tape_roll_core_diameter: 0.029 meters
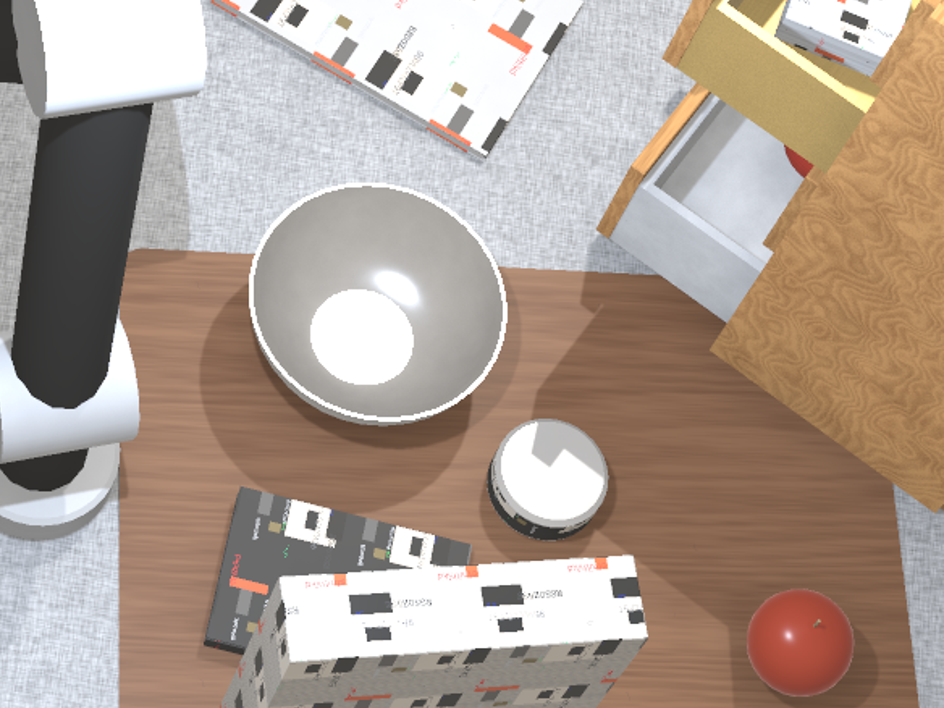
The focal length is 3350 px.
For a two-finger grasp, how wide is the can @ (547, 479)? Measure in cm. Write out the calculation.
Depth ≈ 243.5 cm
Edges: (495, 453), (599, 505)
Size in pixels = √((599 − 495)² + (505 − 453)²) = 116 px
Real size = depth × size in pixels ÷ focal length = 243.5 × 116 ÷ 3350 = 8.4 cm
